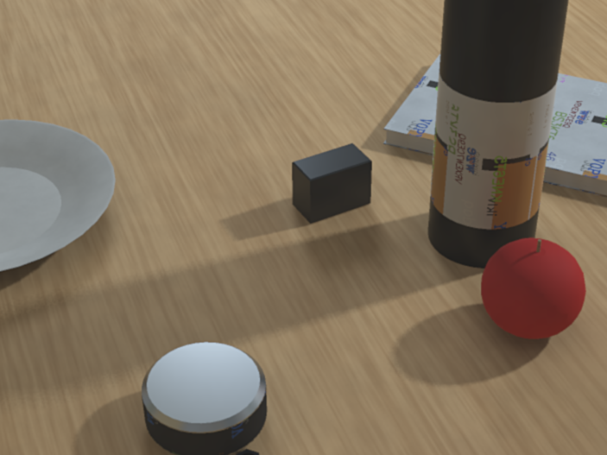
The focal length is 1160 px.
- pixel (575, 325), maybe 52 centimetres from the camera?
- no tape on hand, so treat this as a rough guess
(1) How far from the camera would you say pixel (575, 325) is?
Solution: 88.2 centimetres
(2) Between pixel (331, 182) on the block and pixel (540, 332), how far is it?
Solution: 22.6 centimetres
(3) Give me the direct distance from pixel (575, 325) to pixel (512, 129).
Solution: 15.7 centimetres
